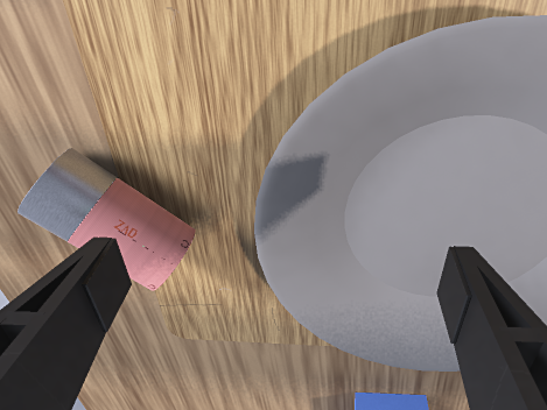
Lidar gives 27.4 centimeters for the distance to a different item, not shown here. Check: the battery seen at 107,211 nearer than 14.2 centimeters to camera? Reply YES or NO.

NO

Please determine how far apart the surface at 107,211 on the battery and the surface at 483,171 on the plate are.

The segment joining the surface at 107,211 on the battery and the surface at 483,171 on the plate has a length of 15 centimeters.

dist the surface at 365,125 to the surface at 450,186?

A straight line from the surface at 365,125 to the surface at 450,186 would be 4.9 centimeters long.

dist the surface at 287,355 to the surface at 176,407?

Taking depth into account, the surface at 287,355 and the surface at 176,407 are 10.6 centimeters apart.

